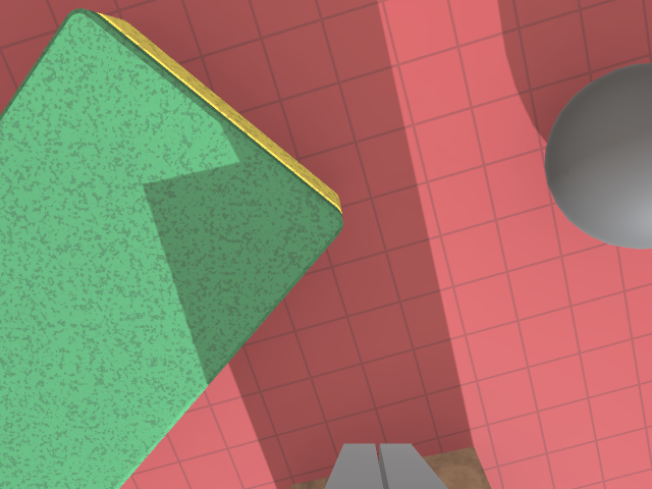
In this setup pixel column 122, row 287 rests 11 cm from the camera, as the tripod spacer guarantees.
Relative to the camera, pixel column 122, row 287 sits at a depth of 11 cm.
